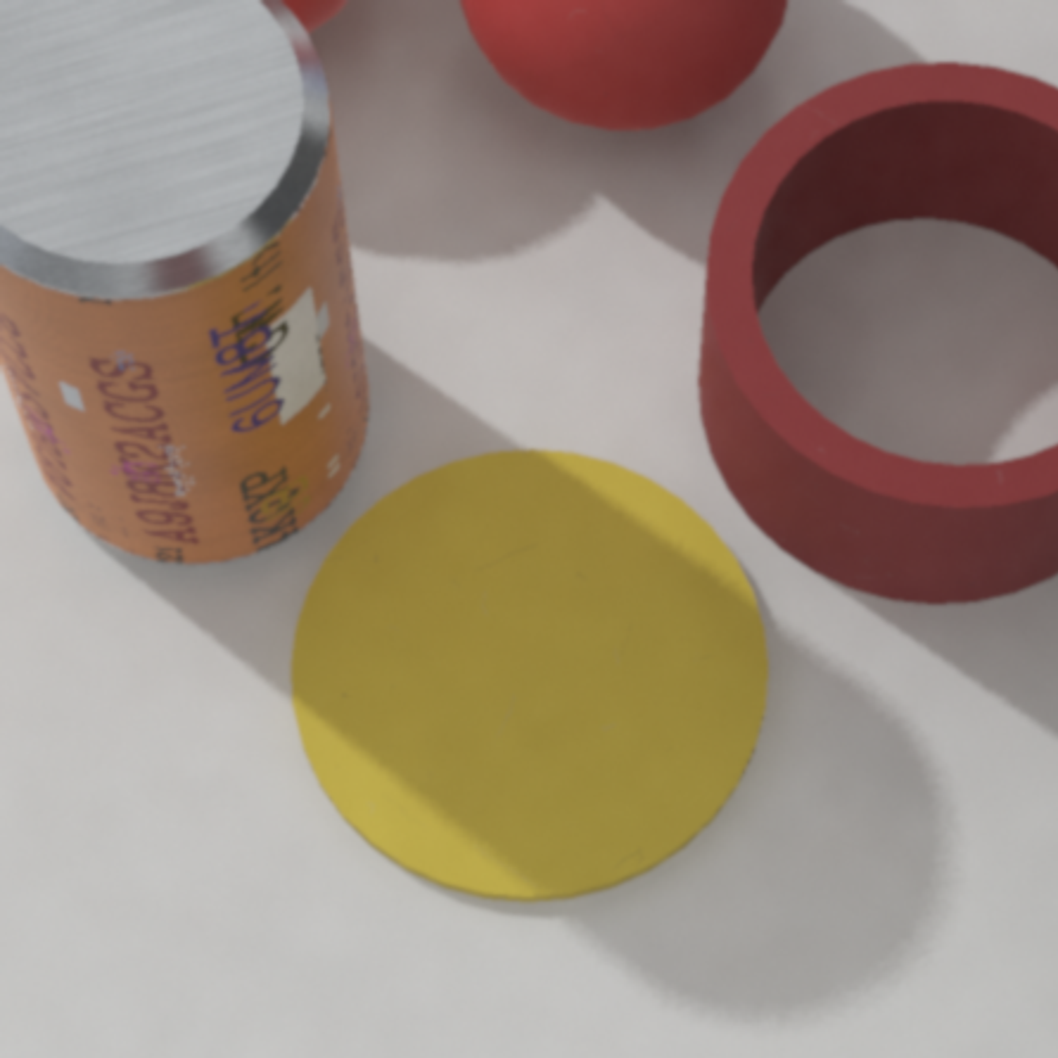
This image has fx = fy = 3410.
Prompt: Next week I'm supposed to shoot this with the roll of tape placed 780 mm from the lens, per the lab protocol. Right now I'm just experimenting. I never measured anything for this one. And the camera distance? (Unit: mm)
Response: 676

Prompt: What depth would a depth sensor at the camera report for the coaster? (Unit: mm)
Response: 649

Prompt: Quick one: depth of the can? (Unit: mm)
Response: 548

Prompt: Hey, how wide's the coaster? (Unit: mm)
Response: 90

